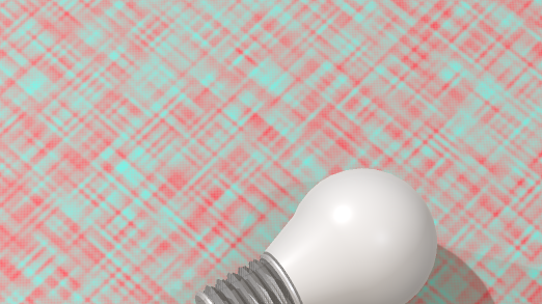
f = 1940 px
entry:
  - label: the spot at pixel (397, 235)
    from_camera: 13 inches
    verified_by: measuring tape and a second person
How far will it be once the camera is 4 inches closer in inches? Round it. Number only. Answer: 9
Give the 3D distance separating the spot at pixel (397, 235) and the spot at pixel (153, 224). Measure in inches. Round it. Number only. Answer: 2
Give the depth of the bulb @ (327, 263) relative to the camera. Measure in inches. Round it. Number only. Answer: 13
